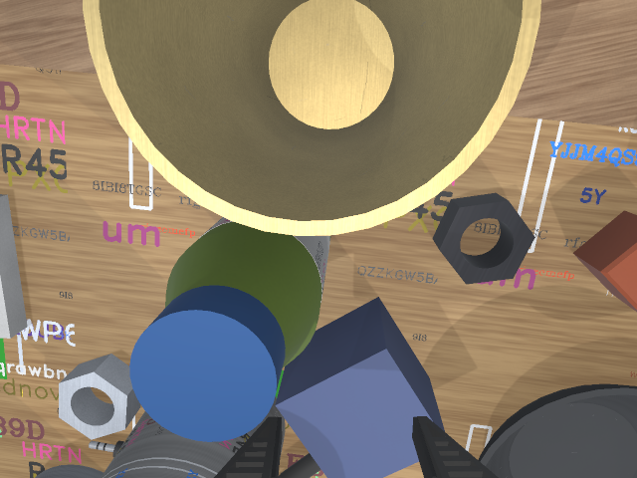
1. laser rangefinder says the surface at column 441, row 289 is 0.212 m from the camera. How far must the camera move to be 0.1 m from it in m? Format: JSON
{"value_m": 0.112}
